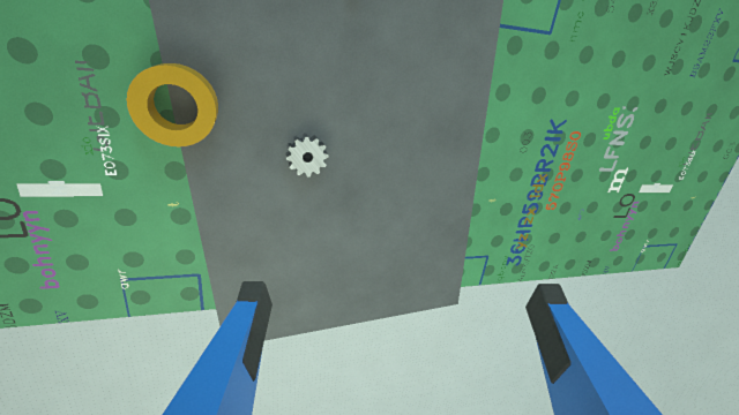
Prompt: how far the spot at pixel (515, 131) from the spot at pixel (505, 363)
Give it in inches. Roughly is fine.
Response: Estimated: 75 inches.

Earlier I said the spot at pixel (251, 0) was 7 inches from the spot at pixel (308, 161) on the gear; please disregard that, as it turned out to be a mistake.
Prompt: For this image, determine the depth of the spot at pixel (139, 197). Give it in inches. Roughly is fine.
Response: I'd estimate 12 inches.

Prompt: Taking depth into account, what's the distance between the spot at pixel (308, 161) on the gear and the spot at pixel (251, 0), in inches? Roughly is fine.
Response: Just about 5 inches.

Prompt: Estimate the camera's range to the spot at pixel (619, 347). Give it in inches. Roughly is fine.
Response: I'd say 86 inches.

